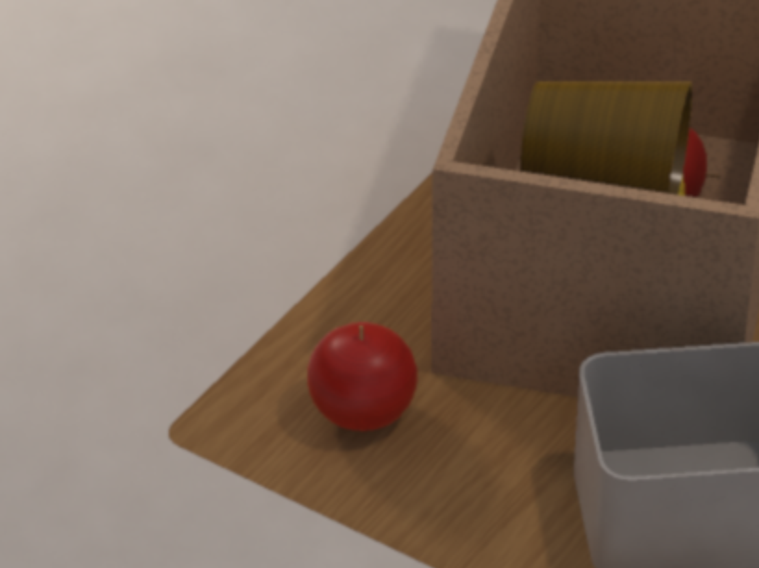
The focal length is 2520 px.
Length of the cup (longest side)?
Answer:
0.1 m.
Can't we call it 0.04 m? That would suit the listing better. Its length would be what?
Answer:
0.1 m.
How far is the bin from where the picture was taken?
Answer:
1.59 m.
